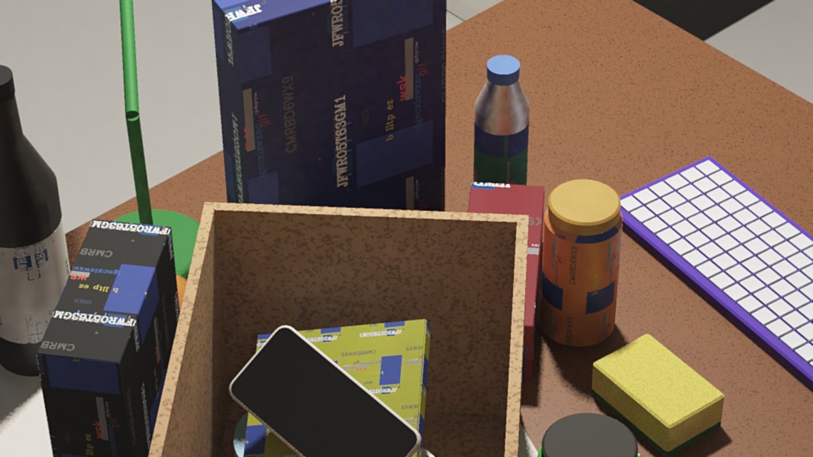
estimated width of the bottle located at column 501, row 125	0.05 meters
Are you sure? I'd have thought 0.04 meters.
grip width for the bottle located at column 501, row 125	0.05 meters
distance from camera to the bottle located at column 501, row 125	2.01 meters
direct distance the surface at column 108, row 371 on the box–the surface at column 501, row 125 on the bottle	0.54 meters
